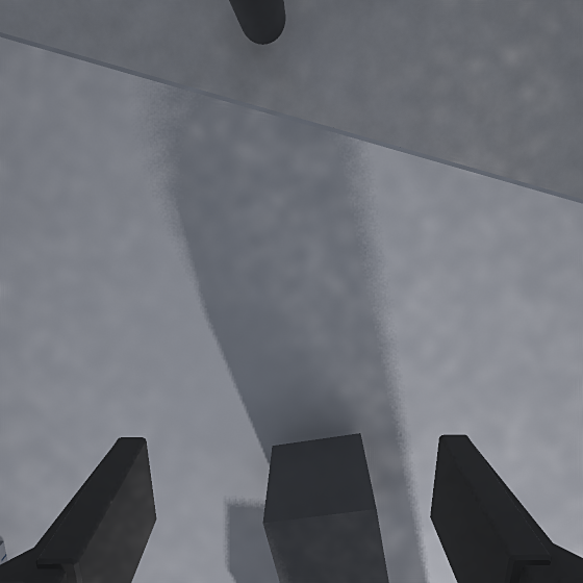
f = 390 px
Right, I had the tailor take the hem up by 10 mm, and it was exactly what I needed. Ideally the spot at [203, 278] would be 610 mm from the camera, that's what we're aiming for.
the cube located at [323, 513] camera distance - 168 mm
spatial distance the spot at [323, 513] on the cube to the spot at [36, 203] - 192 mm
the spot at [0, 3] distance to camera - 758 mm
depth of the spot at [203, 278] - 189 mm
